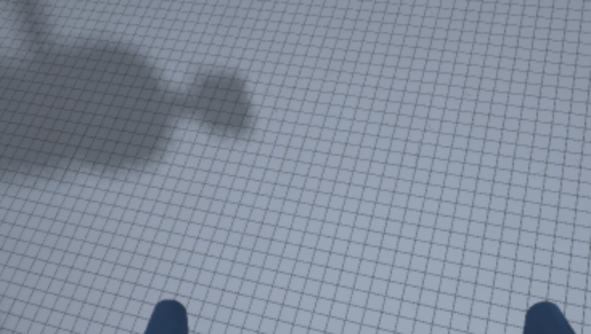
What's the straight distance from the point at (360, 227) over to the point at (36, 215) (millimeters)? about 217 mm
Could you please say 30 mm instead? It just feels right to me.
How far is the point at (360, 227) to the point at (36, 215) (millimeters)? about 217 mm
